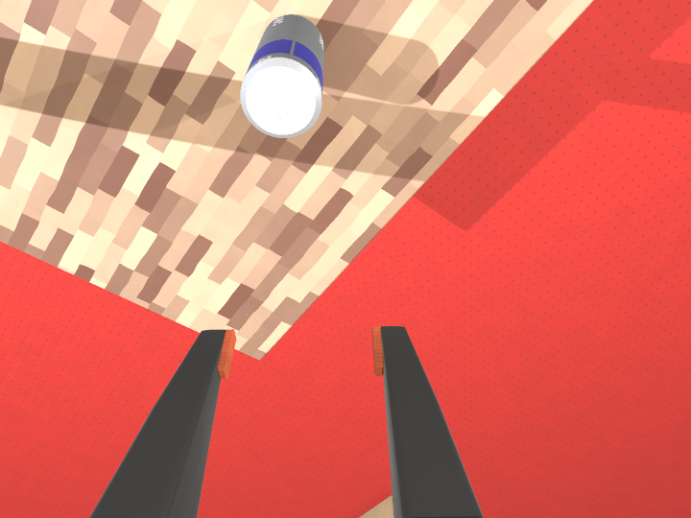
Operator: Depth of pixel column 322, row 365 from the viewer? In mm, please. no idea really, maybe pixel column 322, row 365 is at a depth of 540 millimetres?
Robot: 1649
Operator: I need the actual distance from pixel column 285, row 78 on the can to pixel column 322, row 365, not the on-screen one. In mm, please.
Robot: 1403
